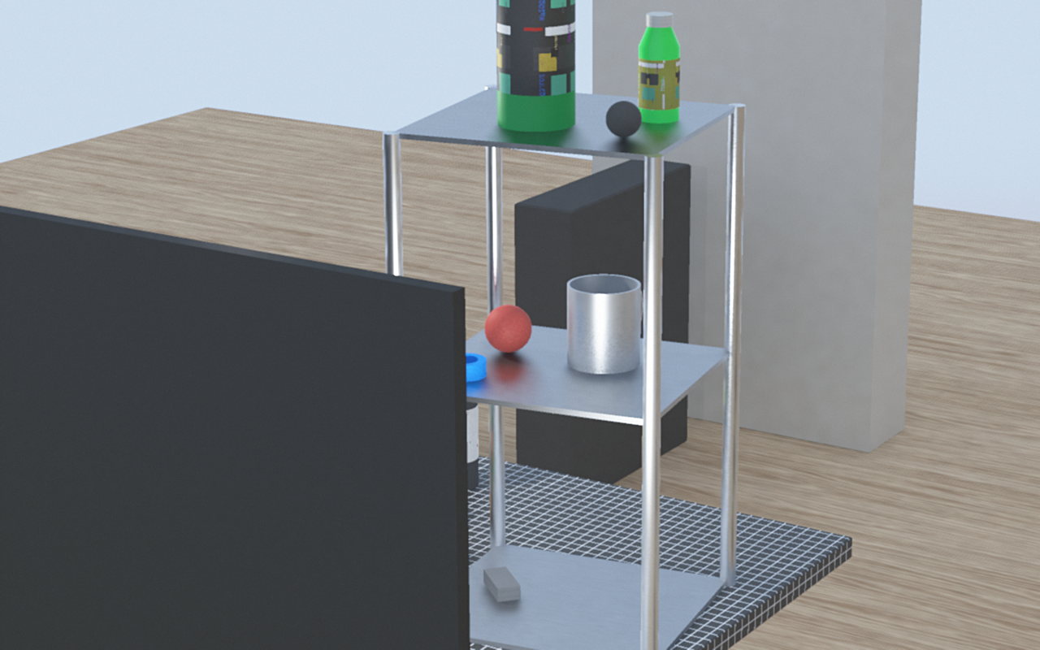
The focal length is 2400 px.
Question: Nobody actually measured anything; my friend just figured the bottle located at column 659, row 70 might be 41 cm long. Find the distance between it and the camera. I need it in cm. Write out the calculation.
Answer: Real size ≈ 12.4 cm
Endpoints: (658, 11), (658, 123)
Size in the image = 123 − 11 = 112 px
Depth = focal length × real size ÷ size in the image = 2400 × 12.4 ÷ 112 = 265.7 cm
